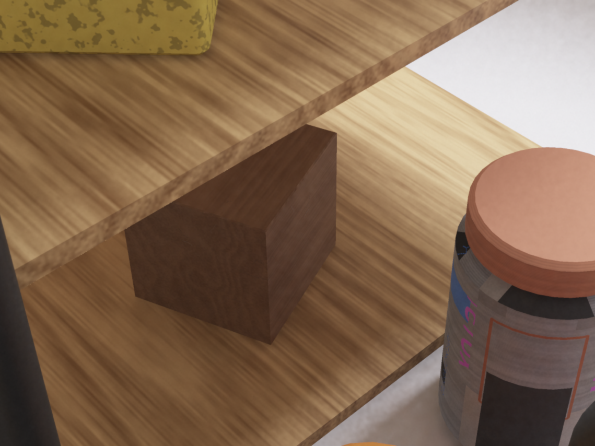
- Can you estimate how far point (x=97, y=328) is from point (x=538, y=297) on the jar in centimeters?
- 18.2 centimetres
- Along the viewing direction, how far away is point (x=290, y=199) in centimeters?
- 40.9 centimetres
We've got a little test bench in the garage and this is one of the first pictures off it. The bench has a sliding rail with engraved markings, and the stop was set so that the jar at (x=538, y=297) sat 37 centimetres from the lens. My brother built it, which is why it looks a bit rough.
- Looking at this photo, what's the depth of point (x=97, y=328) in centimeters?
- 48 centimetres
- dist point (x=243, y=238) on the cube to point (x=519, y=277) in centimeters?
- 11.6 centimetres
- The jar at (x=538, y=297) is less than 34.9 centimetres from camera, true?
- Nope
